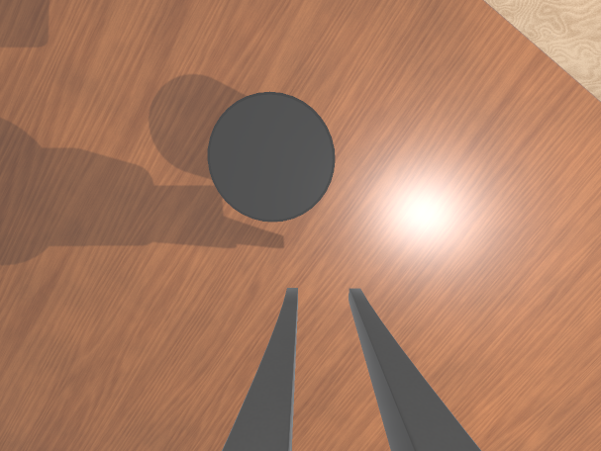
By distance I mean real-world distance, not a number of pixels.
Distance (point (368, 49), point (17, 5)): 8.4 inches
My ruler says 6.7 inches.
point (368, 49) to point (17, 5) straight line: 6.7 inches
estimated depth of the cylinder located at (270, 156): 3.7 inches
